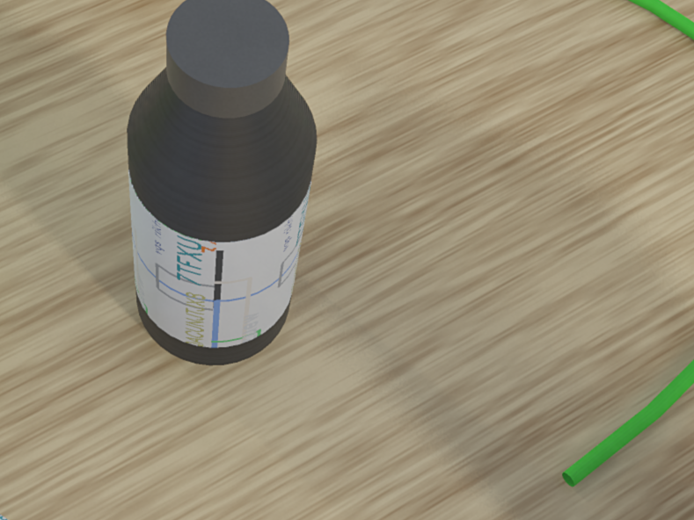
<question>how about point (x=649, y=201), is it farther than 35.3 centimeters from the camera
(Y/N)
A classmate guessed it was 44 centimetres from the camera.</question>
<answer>Y.</answer>
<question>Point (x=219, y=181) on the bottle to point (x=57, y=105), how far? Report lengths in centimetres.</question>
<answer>15.5 centimeters.</answer>
